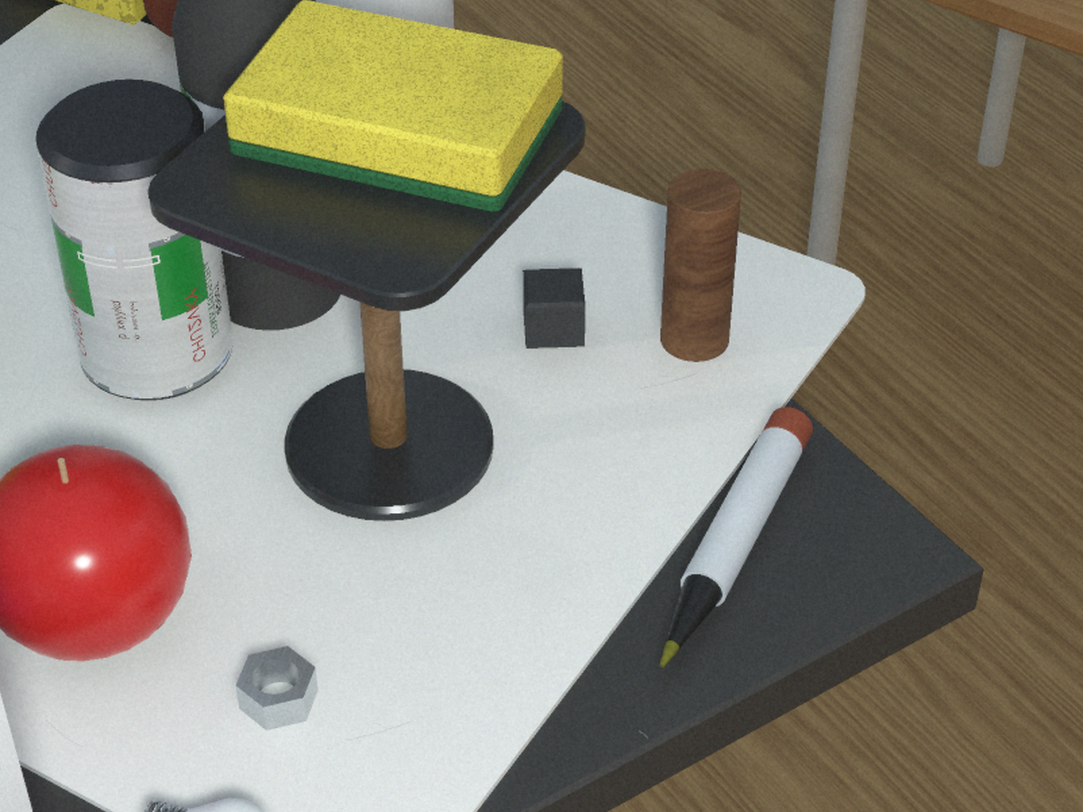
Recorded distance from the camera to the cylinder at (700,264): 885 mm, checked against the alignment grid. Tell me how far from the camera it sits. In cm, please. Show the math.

Depth = 88.5 cm (given)
So the depth is 88.5 cm.
